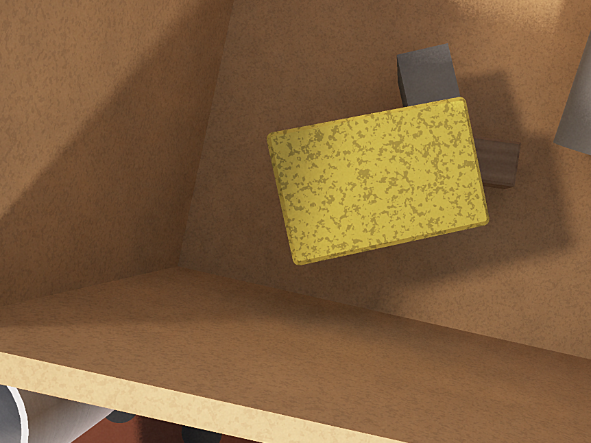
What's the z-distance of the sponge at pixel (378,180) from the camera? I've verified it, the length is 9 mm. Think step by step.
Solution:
9 mm can't be right, so I'll go by the picture.
Real size ≈ 9.3 cm
Endpoints: (280, 200), (476, 158)
Size in the image = √((476 - 280)² + (200 - 158)²) = 200 px
Focal length ≈ 590 px
Distance = focal length × real size / size in the image = 590 × 9.3 / 200 = 27.4 cm
